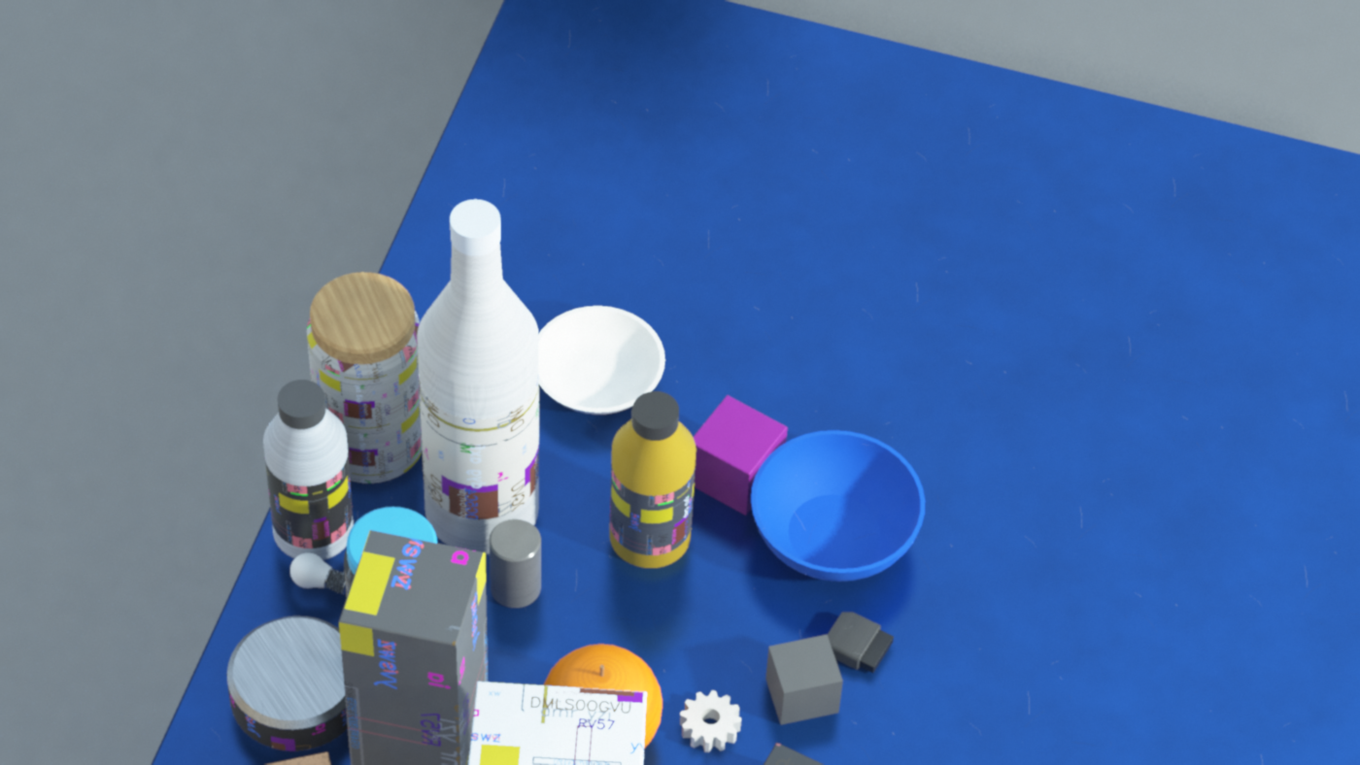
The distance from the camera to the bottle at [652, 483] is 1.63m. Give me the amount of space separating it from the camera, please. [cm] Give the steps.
Distance from the camera ≈ 163.0 cm (as stated)
There's nothing to calculate: the depth is 163.0 cm.
